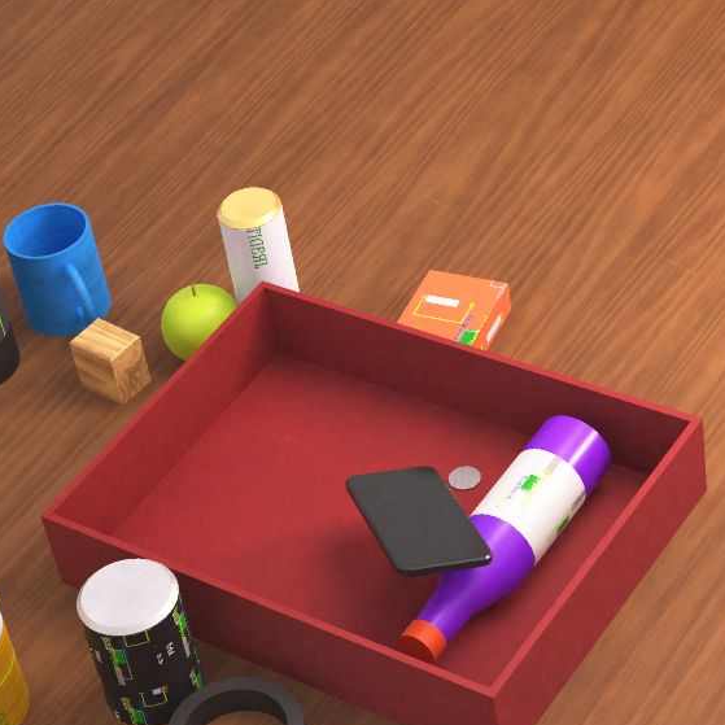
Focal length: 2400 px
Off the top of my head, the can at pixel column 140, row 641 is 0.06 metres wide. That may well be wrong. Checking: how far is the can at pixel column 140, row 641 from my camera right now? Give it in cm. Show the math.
Actual size ≈ 7.2 cm
Edge pixels: (93, 658), (190, 628)
Size in the image = √((190 − 93)² + (658 − 628)²) = 102 px
Depth = focal length × actual size / size in the image = 2400 × 7.2 / 102 = 169.4 cm
